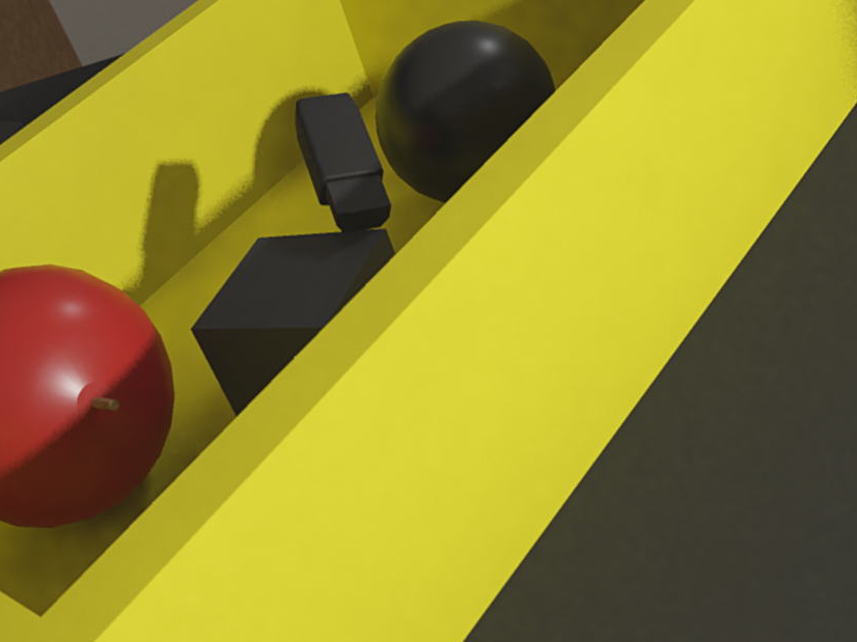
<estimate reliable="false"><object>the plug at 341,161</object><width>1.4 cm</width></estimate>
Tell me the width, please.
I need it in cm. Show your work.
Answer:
Depth: about 28.6 cm
Endpoints: (309, 173), (374, 151)
Size in the image = sqrt((374 - 309)^2 + (173 - 151)^2) = 69 px
Focal length: about 1070 px
Actual size = depth * size in the image / focal length = 28.6 * 69 / 1070 = 1.8 cm
